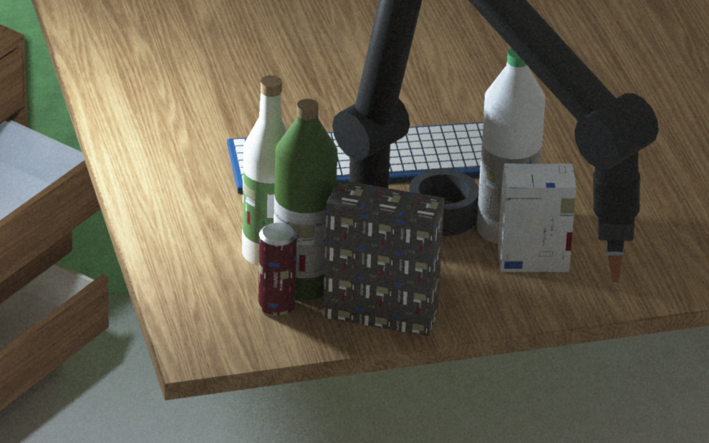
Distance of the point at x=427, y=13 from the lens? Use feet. 18.3 ft.
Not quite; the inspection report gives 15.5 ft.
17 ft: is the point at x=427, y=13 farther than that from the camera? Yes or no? No.
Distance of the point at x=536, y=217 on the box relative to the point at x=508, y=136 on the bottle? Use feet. 0.3 ft.
